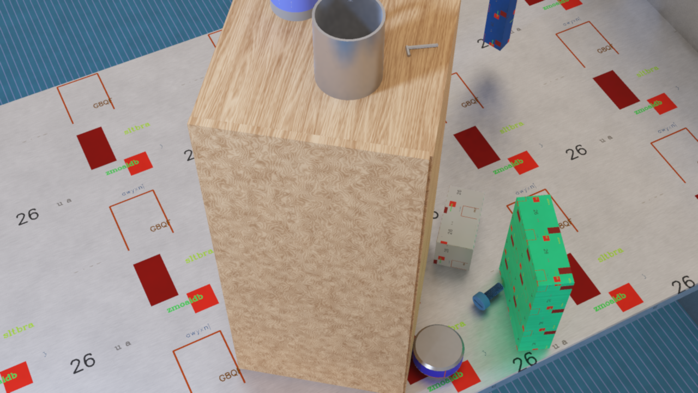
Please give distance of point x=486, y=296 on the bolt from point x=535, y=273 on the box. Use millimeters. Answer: approximately 204 mm
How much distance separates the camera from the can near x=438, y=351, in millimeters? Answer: approximately 1584 mm
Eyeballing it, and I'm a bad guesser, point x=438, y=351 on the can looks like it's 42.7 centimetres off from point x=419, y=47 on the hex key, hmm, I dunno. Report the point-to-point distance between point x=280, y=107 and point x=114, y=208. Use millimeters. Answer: approximately 783 mm
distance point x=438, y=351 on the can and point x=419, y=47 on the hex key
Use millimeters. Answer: approximately 613 mm
